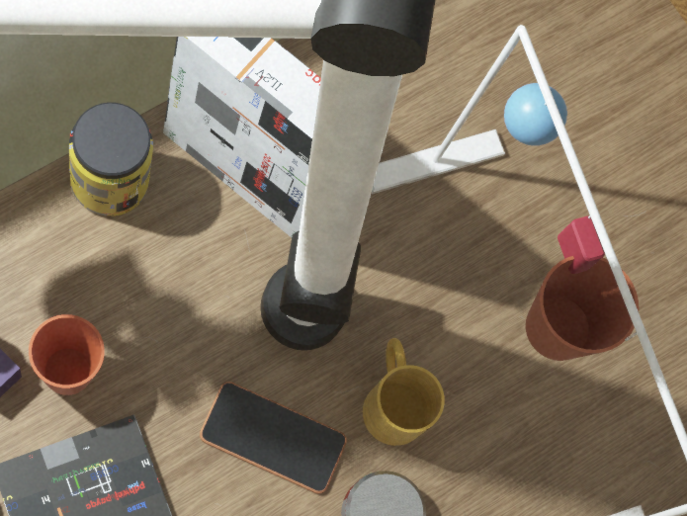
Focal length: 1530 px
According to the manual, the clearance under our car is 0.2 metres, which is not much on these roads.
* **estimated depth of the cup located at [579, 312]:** 1.5 metres
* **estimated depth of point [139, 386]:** 1.6 metres
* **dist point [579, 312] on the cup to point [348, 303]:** 0.2 metres
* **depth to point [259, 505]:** 1.6 metres
